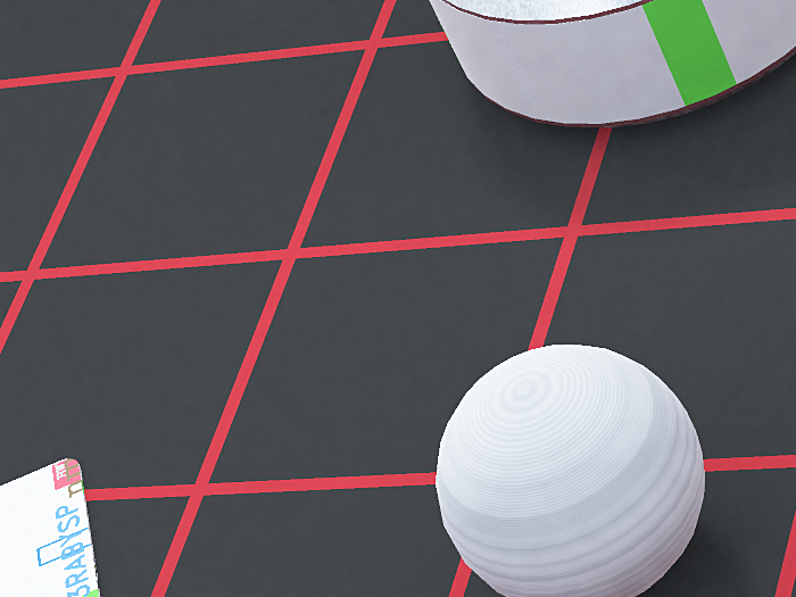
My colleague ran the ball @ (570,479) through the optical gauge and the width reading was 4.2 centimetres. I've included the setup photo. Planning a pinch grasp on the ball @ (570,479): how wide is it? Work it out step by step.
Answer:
Real span ≈ 4.2 cm (given)
Answer: 4.2 cm
